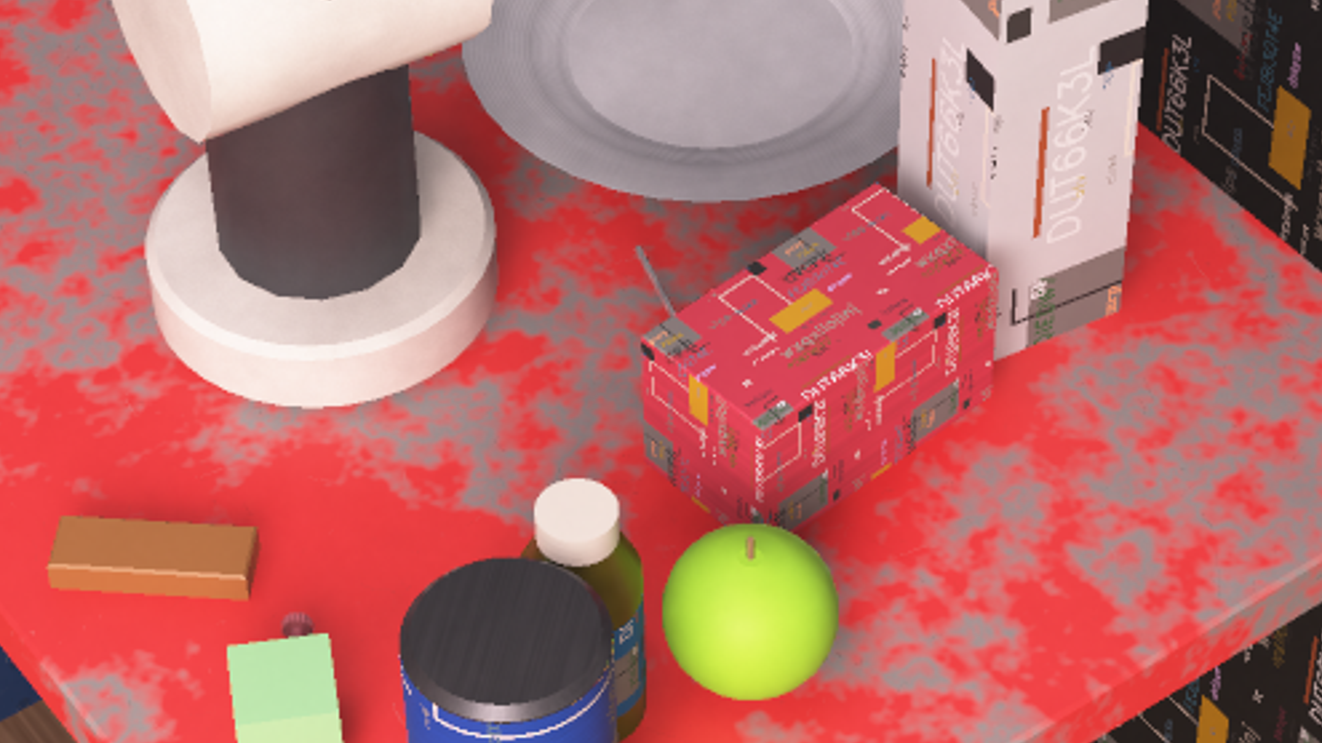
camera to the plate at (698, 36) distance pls 5.7 ft.
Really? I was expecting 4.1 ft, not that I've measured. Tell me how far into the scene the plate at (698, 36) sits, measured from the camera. 5.7 ft.
